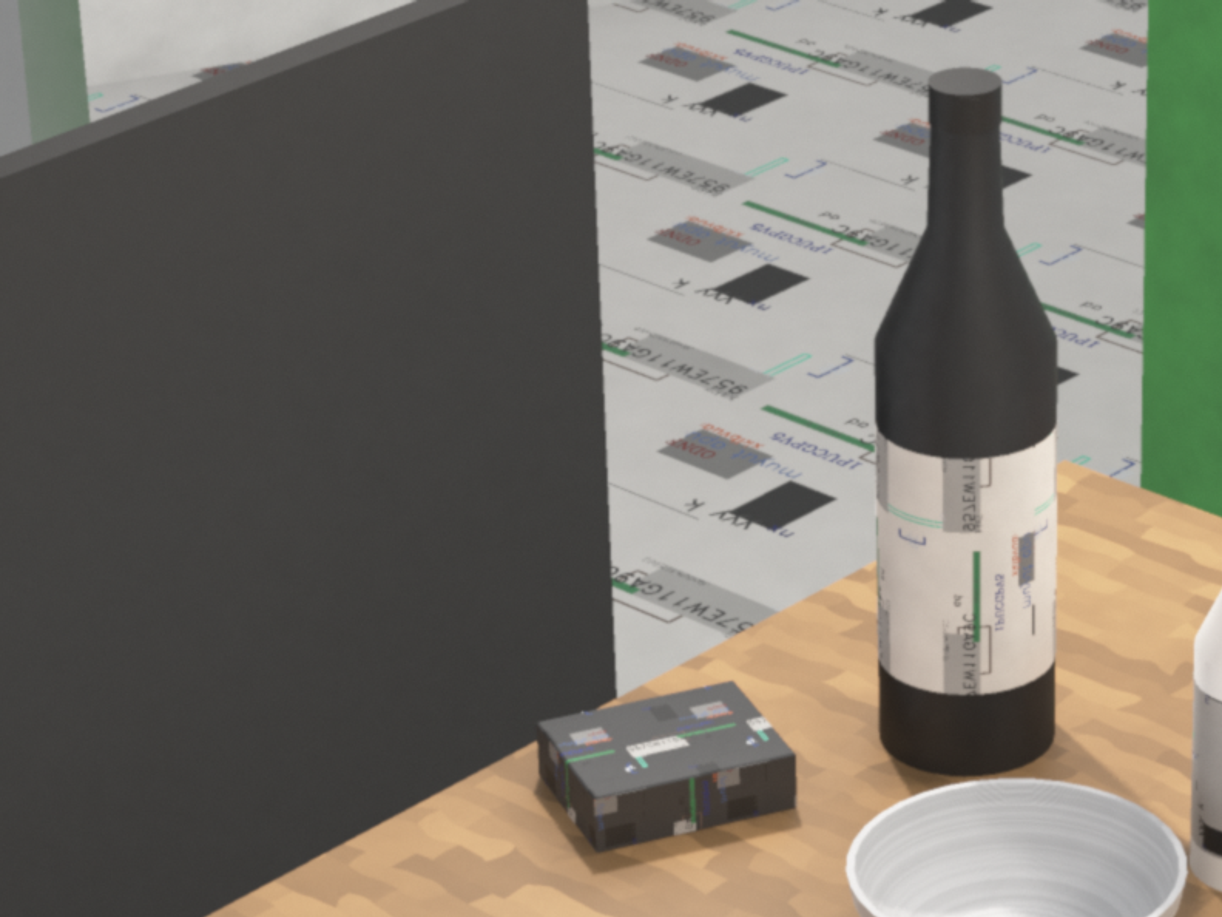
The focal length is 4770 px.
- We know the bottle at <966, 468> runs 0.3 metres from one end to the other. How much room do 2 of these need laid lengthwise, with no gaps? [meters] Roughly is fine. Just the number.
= 0.6
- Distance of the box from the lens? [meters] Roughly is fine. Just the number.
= 1.9
